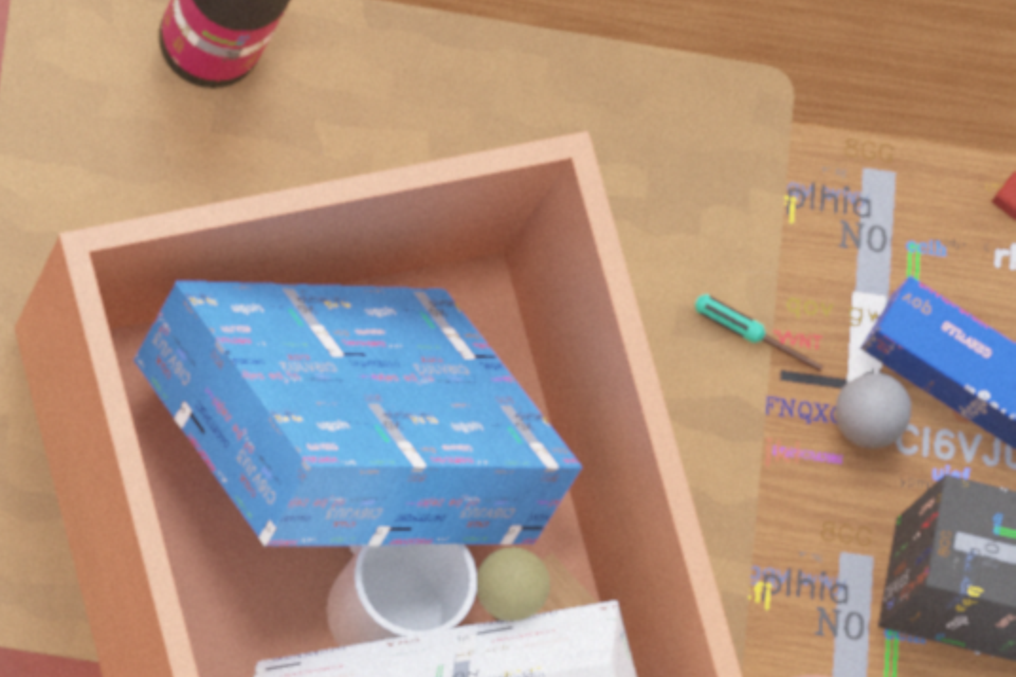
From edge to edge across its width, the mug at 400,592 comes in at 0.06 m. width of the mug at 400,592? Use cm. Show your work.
Actual size ≈ 6.0 cm (given)
There's nothing to calculate: the width is 6.0 cm.
